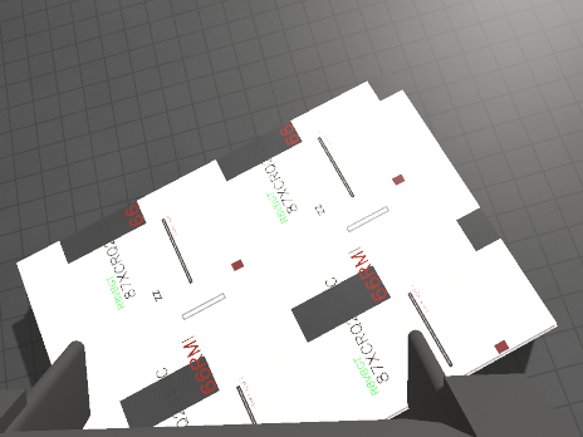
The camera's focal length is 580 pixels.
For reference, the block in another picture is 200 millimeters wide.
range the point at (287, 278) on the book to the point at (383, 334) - 42 millimeters
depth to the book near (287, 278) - 226 millimeters
